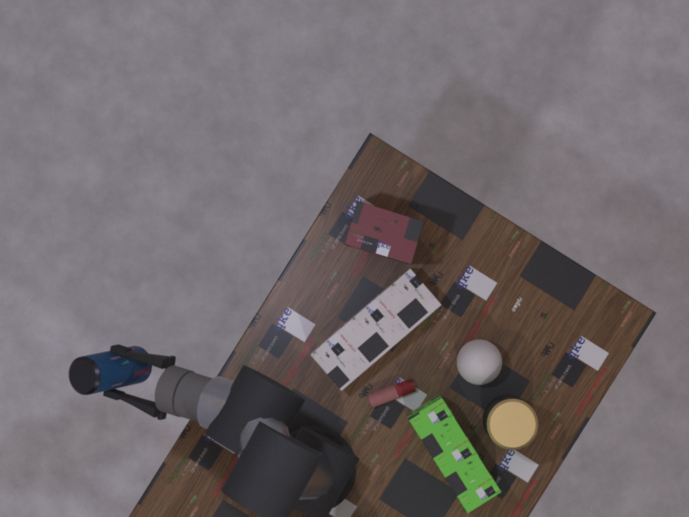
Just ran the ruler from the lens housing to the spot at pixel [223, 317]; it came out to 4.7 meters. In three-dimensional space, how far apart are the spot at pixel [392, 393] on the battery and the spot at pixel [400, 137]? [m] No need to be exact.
1 meter.

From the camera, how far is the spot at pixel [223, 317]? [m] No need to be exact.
4.7 meters.

